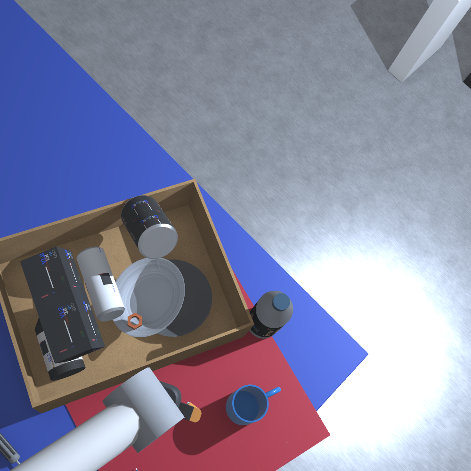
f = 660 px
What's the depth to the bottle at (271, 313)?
117.4 cm

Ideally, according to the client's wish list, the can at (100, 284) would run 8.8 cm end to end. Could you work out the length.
14.1 cm

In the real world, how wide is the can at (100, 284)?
5.2 cm

